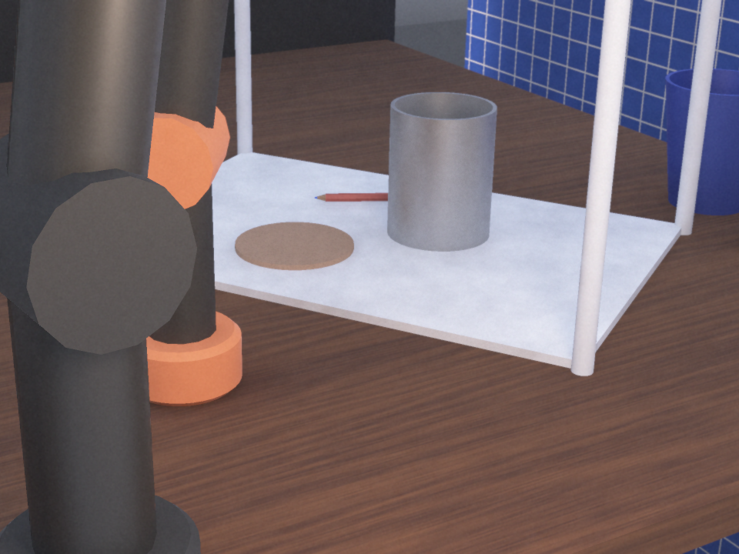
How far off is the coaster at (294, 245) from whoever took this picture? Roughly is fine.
approx. 94 cm

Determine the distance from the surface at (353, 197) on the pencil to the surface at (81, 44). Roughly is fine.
approx. 61 cm

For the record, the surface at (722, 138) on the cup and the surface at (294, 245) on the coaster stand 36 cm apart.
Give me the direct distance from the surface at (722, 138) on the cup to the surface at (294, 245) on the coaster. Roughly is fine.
36 cm

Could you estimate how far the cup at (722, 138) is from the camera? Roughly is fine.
approx. 102 cm

